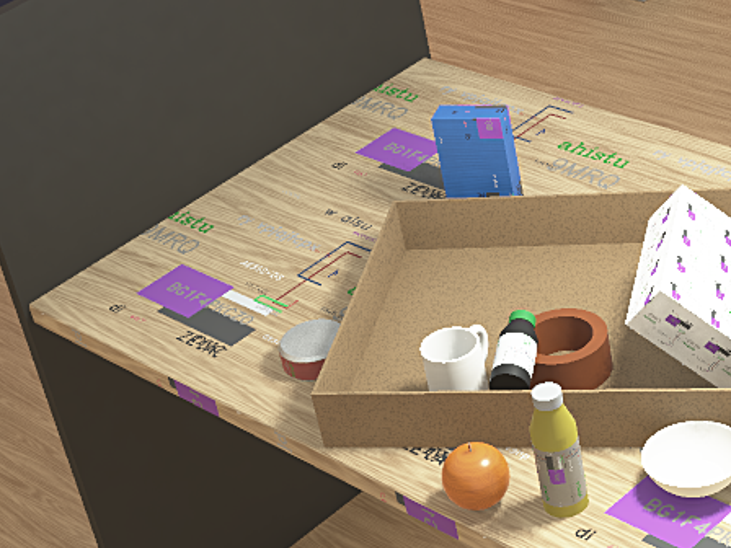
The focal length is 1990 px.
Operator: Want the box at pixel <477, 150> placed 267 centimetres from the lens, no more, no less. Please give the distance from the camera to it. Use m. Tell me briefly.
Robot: Somewhere near 2.46 m.
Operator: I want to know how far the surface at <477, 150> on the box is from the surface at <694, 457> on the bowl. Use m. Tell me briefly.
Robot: About 0.56 m, straight-line.
